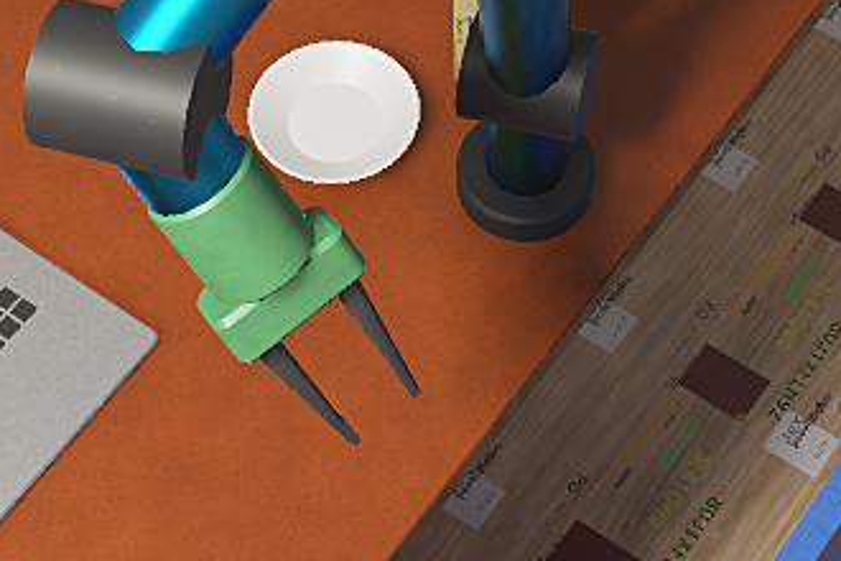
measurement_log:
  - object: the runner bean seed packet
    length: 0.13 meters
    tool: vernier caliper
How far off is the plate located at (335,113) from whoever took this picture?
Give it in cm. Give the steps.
Actual span ≈ 14.3 cm
Endpoints: (248, 112), (419, 112)
Apparent span = 419 − 248 = 171 px
Focal length ≈ 2310 px
Depth = focal length × actual span ÷ apparent span = 2310 × 14.3 ÷ 171 = 193.2 cm
